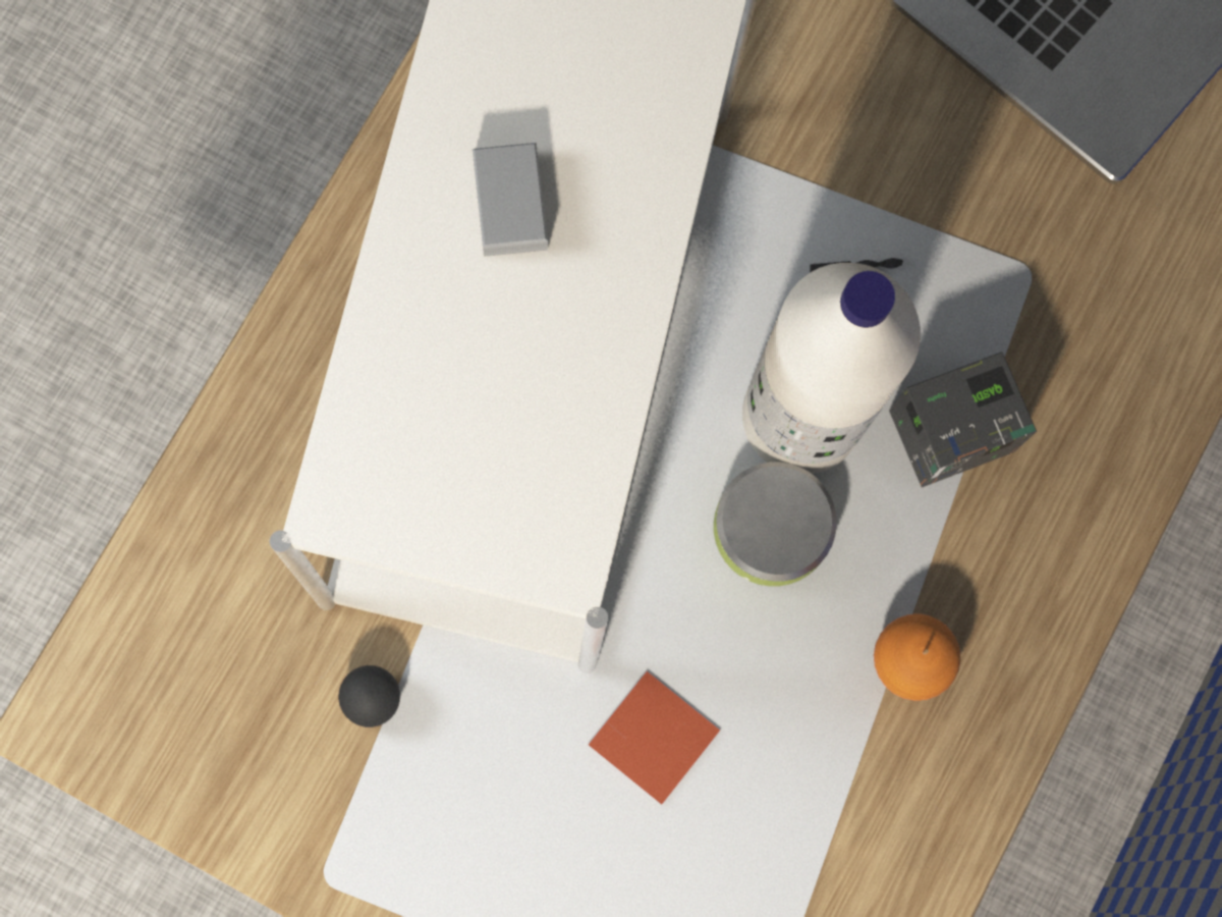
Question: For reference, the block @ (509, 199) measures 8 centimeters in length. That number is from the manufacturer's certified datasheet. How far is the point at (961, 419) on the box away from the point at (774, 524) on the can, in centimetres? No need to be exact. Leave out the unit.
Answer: 18

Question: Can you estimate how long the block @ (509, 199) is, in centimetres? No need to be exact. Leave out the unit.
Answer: 8

